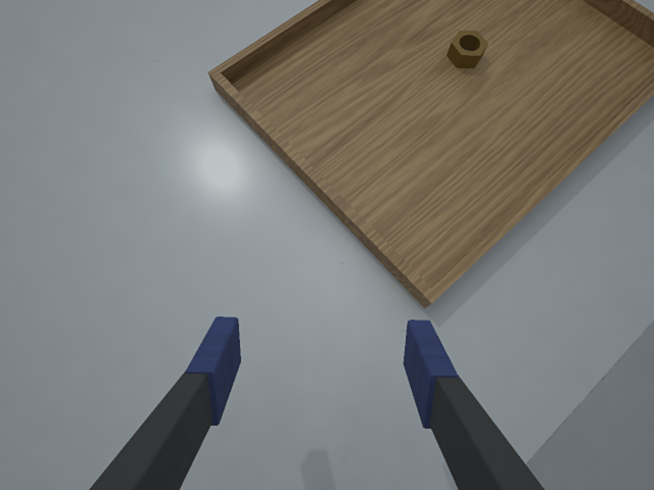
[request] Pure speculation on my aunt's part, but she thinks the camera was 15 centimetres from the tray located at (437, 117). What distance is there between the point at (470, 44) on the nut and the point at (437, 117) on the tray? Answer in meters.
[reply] 0.075 meters
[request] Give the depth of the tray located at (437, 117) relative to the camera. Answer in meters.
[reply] 0.293 meters
